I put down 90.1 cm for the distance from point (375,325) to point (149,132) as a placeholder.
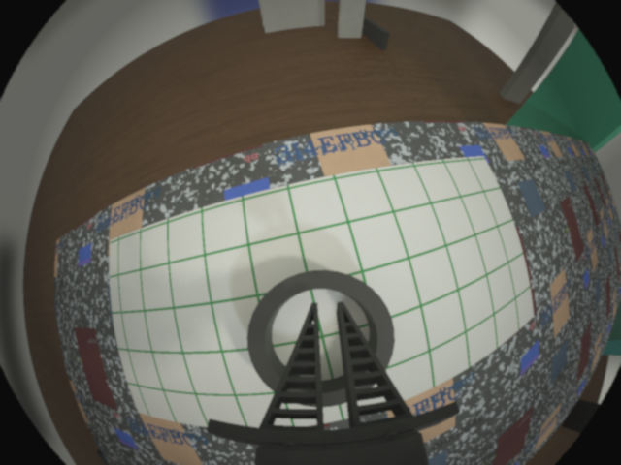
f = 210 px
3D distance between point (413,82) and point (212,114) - 154.7 cm
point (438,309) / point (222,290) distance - 18.3 cm
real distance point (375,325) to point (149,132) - 188.8 cm
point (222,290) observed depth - 15.9 cm
